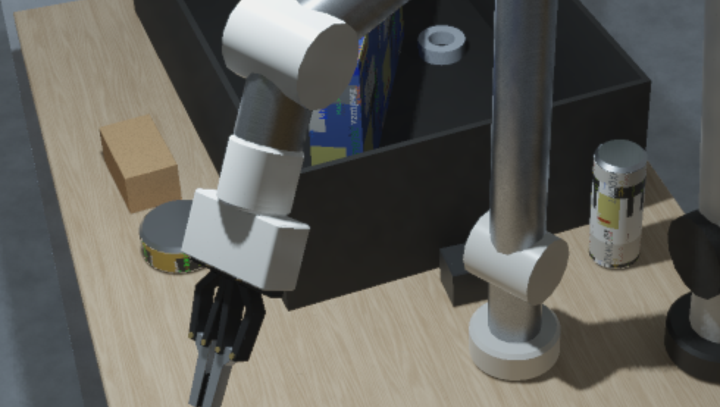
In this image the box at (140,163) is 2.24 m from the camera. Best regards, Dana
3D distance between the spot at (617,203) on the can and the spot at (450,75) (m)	0.48
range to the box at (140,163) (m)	2.24
